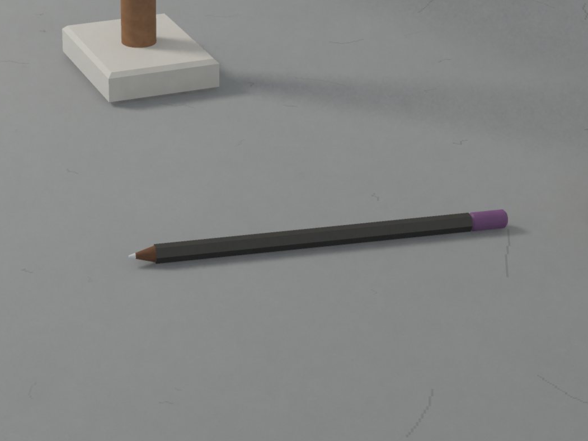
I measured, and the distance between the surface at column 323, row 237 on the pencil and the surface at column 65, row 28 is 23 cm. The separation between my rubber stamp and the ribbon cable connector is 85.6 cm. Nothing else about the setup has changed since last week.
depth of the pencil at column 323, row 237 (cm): 70.8
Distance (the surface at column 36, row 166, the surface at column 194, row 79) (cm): 10.2
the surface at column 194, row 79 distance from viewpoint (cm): 84.5
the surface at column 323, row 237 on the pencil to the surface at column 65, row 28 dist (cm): 23
